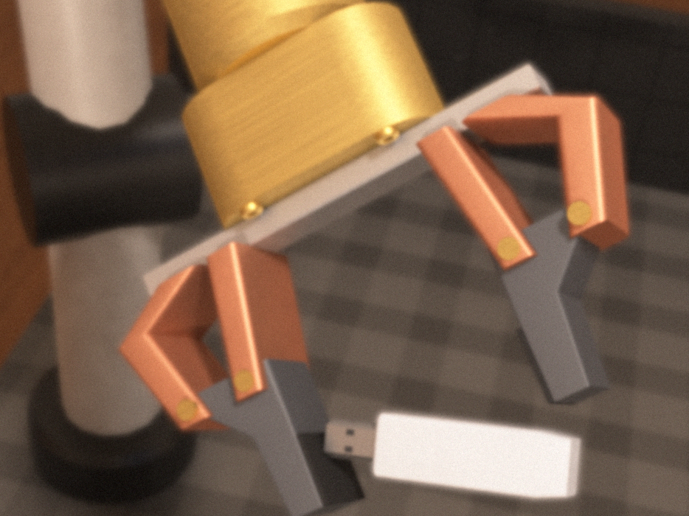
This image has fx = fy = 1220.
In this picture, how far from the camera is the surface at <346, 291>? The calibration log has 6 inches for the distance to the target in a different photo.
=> 30 inches
